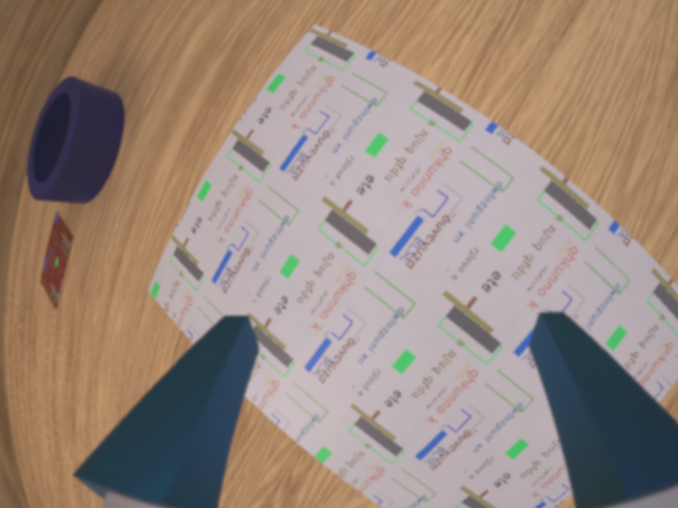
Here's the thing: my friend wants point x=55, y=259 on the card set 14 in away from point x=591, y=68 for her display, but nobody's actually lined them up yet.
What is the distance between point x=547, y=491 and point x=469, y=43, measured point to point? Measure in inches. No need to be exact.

10 in.

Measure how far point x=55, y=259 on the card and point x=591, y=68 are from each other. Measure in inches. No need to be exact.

18 in.

